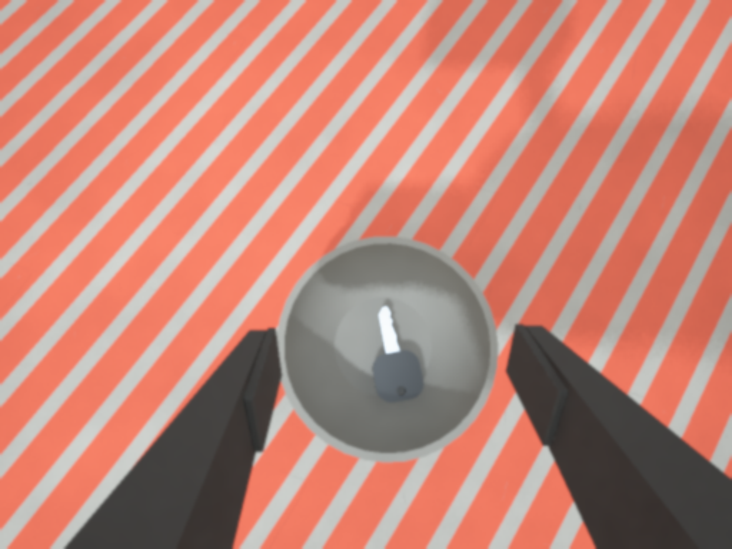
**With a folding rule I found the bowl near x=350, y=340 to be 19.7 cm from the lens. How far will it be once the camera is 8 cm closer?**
11.7 cm

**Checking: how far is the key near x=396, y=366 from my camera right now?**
Approximately 18.8 cm

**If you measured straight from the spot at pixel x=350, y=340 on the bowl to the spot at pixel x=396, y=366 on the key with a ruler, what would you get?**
Approximately 2.7 cm

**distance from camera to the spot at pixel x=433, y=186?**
Approximately 22.2 cm

